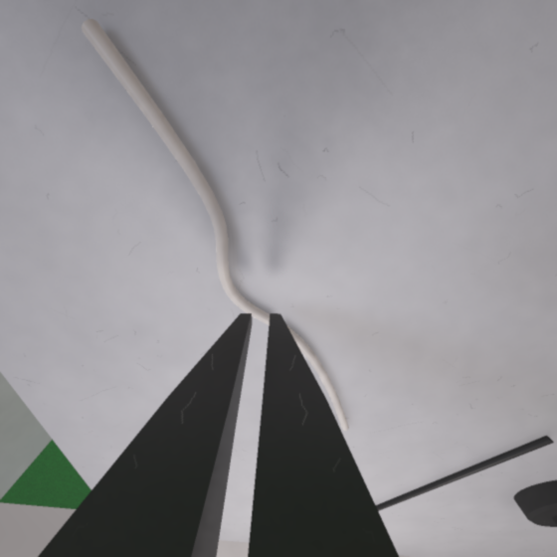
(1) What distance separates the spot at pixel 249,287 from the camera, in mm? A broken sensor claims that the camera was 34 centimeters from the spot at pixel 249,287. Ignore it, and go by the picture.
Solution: 129
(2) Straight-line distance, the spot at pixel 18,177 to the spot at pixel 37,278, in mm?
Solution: 63
